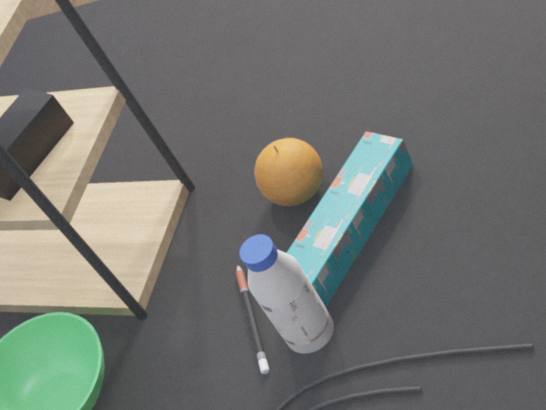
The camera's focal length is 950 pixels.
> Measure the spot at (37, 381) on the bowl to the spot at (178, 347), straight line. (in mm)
around 157 mm
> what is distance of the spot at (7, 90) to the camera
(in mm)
around 1349 mm
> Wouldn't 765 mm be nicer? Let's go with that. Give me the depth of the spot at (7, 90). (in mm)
around 1349 mm
